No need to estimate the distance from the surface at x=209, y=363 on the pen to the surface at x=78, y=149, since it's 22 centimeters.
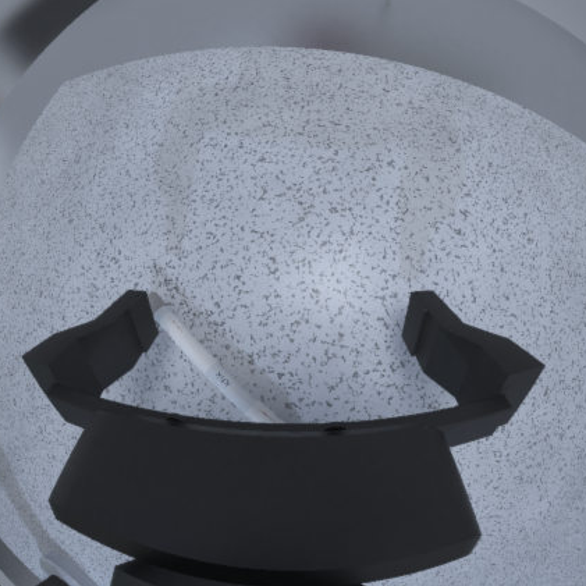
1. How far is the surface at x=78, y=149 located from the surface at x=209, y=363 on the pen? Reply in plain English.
Based on your figure, 22 centimeters.
